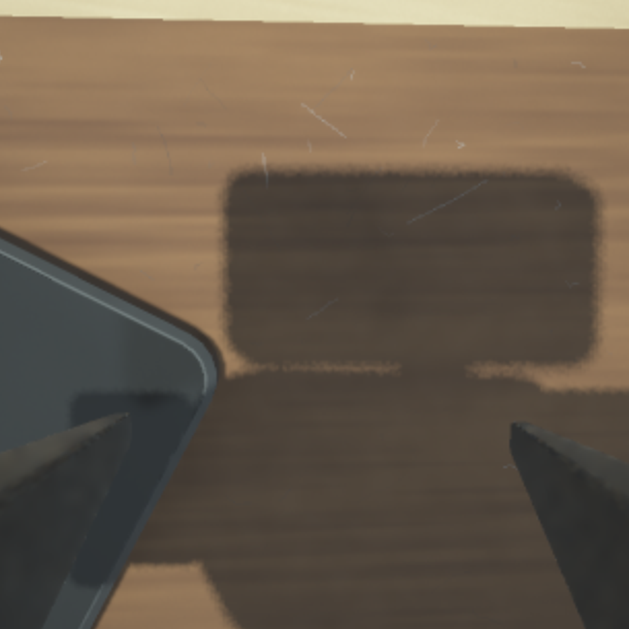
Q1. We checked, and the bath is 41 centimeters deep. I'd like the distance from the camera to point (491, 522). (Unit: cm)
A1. Approx. 13.2 centimeters

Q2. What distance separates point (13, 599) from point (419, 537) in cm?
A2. Approx. 8.3 centimeters

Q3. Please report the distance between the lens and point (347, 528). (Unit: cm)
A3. Approx. 13.1 centimeters

